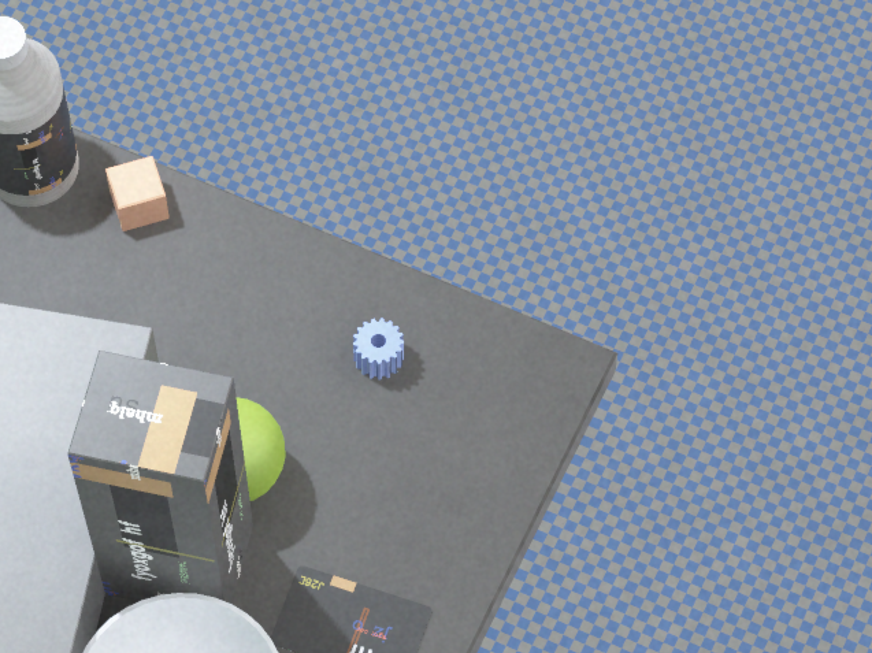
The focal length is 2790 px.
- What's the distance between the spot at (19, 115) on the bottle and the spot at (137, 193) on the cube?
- ~0.1 metres
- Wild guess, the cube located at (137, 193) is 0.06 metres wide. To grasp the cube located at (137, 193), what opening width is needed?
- The cube located at (137, 193): about 0.03 metres.
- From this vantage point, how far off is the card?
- Depth: 1.68 metres.
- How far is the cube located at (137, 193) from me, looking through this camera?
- It's 1.77 metres away.
